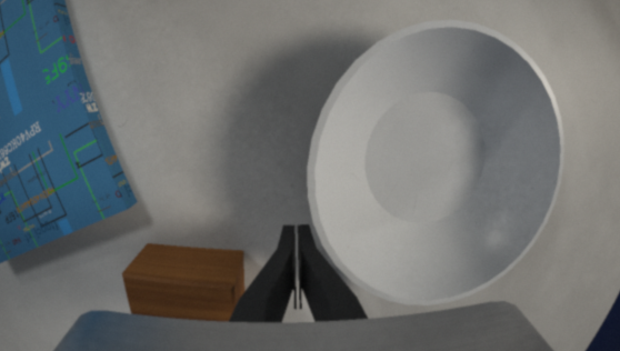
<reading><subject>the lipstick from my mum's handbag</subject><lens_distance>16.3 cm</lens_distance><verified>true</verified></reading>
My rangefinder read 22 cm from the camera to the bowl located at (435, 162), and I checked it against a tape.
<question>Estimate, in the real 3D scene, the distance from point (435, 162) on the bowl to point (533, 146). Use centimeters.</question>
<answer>Roughly 7.4 cm</answer>
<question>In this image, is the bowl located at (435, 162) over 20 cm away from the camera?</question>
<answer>Yep</answer>
